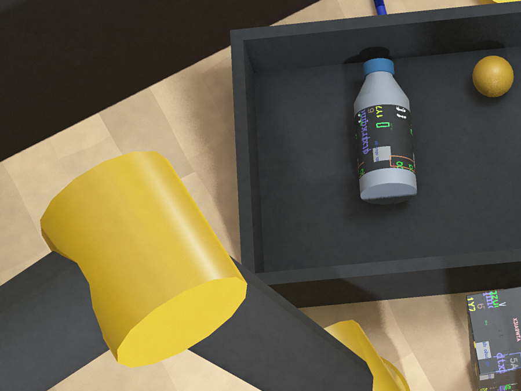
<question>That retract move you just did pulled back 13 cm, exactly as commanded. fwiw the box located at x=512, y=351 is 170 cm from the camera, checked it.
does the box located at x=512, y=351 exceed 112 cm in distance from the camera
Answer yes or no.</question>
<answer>yes</answer>
